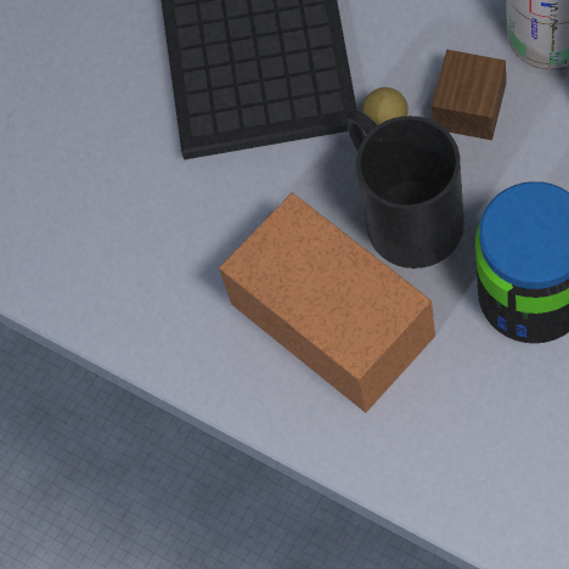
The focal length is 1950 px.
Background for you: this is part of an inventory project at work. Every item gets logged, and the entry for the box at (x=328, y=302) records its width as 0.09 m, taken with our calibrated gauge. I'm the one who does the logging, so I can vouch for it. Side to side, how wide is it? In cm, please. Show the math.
Real span: about 9.0 cm, as given
Answer: 9.0 cm
